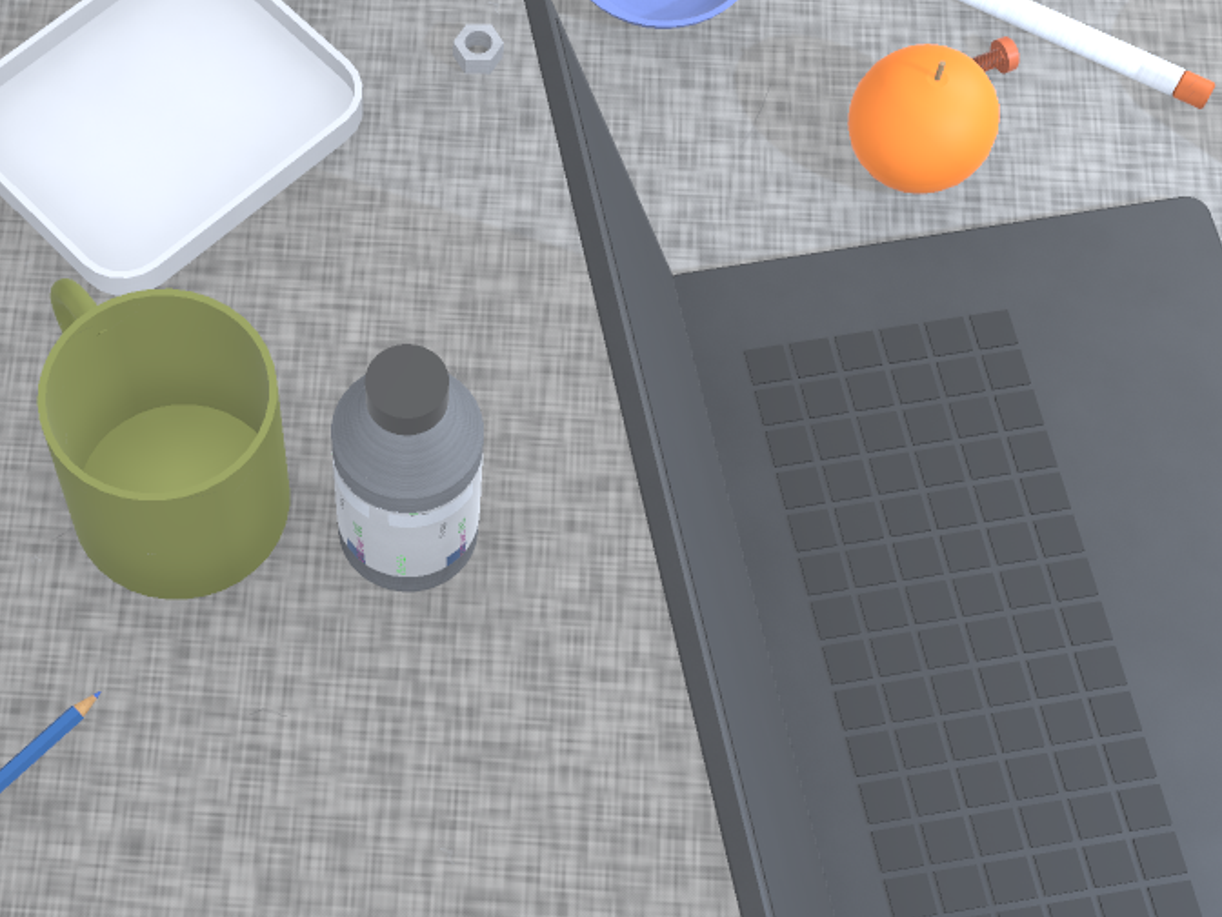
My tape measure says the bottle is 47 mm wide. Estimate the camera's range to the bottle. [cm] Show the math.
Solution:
Actual size: about 4.7 cm (your figure)
Opposite edges: (333, 467), (480, 467)
Size in the image = 480 - 333 = 147 px
Focal length: about 2270 px
Depth = focal length * actual size / size in the image = 2270 * 4.7 / 147 = 72.6 cm
